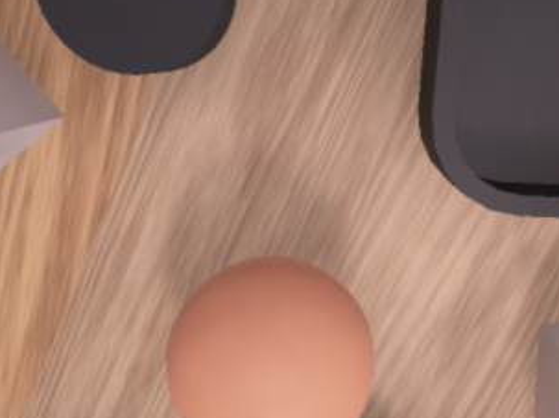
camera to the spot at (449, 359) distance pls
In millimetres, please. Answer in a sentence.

Seen from the camera, the spot at (449, 359) lies at a depth of 207 millimeters.

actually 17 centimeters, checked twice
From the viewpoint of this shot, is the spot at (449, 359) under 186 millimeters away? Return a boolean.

True

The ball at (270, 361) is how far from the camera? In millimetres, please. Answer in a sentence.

The camera sees the ball at (270, 361) at a depth of 123 millimeters.

